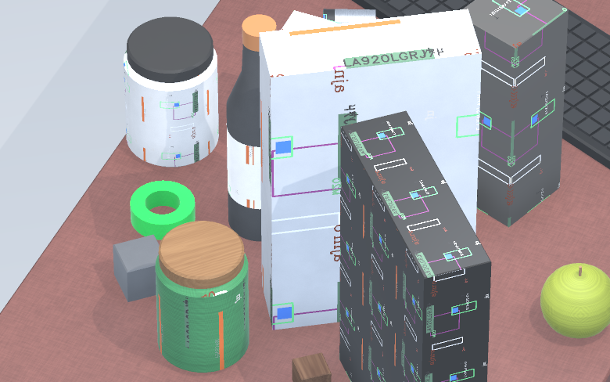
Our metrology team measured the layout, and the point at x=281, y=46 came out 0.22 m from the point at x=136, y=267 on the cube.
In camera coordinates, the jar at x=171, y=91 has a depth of 3.13 m.
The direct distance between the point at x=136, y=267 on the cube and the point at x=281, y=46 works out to 0.22 m.
